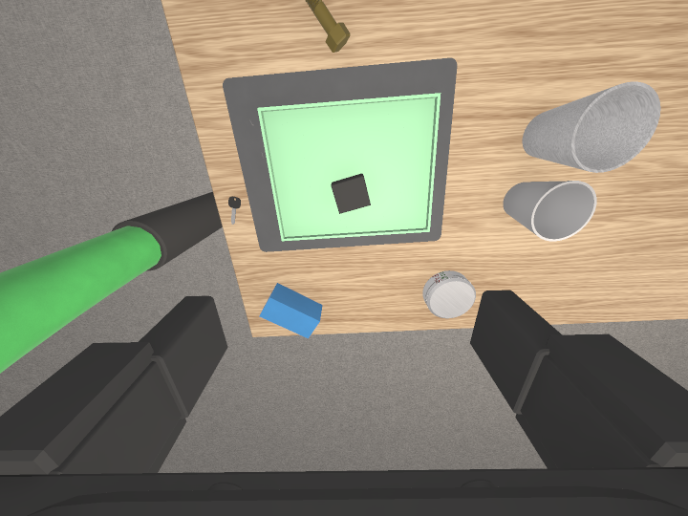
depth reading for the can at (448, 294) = 42.4 cm.
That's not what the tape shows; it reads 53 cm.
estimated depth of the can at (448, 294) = 53 cm.
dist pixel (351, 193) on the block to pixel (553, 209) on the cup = 37.6 cm.
